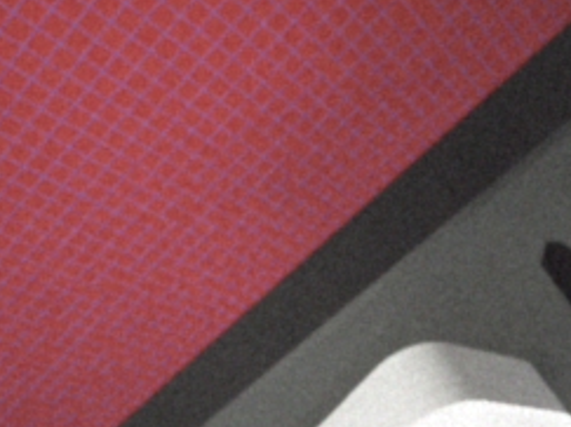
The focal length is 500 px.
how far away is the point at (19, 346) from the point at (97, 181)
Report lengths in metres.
0.529
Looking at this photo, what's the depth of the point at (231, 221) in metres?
1.172
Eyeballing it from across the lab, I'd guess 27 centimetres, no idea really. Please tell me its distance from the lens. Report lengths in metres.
1.172
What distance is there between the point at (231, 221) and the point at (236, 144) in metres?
0.215
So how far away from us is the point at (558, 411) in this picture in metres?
0.195
